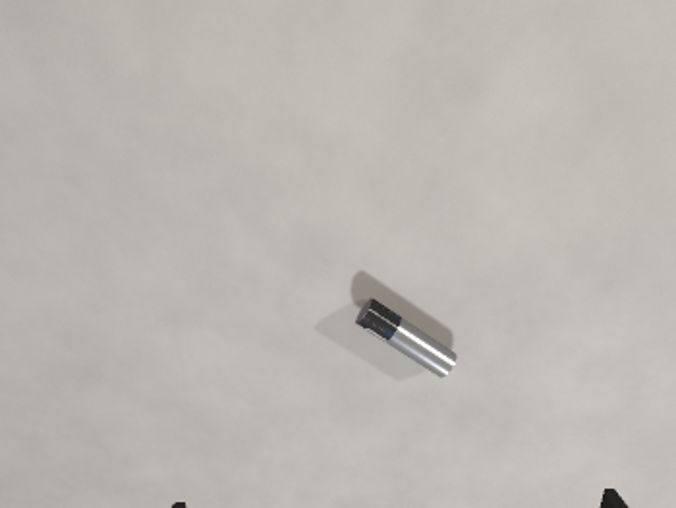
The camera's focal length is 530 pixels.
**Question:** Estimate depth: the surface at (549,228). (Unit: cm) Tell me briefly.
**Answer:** Depth: 29.1 centimeters.

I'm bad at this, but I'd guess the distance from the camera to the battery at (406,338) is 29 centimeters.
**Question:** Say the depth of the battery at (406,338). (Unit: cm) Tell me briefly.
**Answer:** Looks like 31.3 centimeters.

